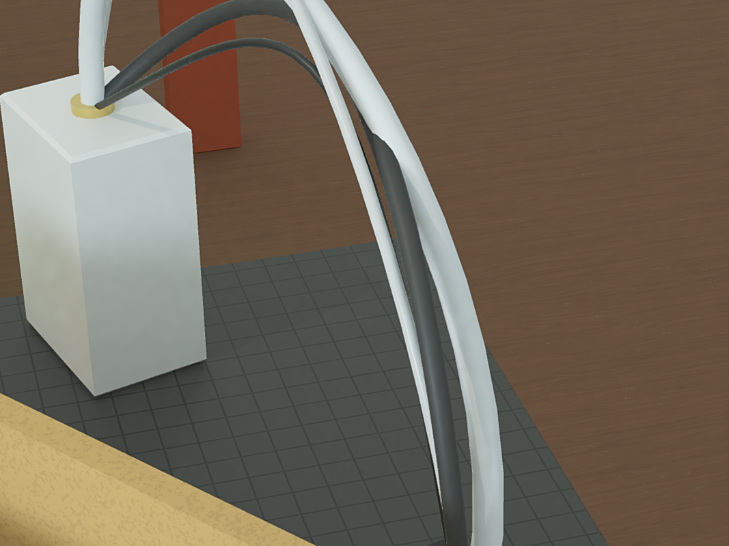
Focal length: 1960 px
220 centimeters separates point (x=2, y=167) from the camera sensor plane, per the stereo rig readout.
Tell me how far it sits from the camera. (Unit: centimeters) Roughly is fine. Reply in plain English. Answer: Point (x=2, y=167) sits 220 centimeters from the camera.
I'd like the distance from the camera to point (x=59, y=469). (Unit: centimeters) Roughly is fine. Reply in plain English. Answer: The range from the camera to point (x=59, y=469) is 54 centimeters.
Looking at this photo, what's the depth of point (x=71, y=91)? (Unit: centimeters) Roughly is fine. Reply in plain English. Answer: Point (x=71, y=91) has a depth from the camera of 71 centimeters.
